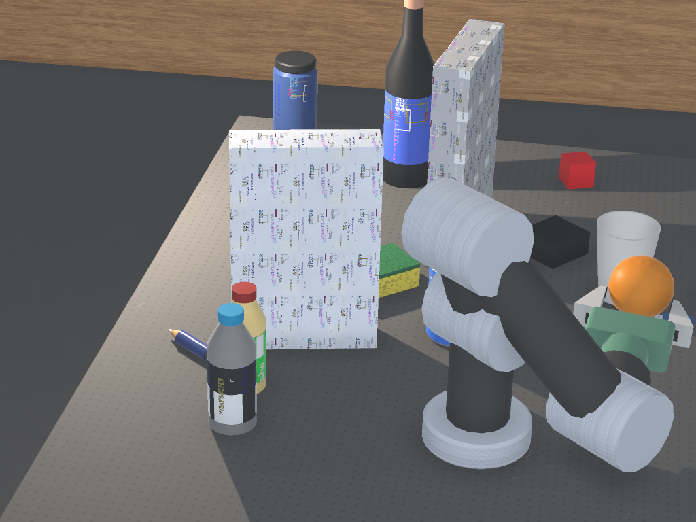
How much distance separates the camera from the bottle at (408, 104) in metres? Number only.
2.46
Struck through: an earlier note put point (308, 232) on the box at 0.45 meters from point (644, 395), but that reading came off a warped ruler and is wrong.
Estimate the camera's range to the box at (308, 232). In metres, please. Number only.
2.03
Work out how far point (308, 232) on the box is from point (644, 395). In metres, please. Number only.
0.47
